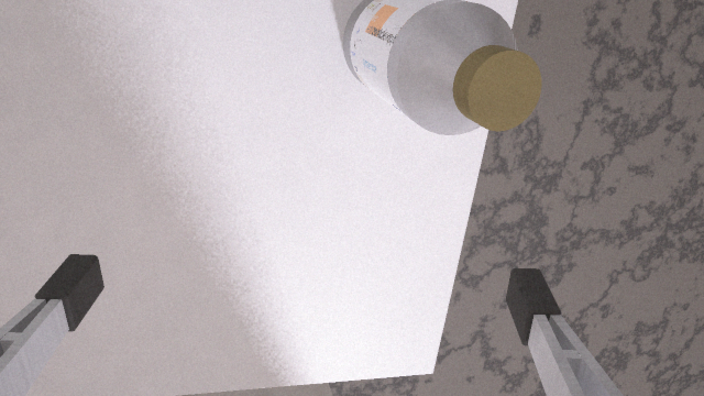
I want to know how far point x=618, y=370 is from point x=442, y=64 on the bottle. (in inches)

70.9 in

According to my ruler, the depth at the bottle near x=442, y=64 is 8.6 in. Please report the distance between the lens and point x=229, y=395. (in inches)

28 in

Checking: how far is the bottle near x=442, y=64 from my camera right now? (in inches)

8.6 in

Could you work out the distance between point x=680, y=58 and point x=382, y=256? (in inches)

50.6 in

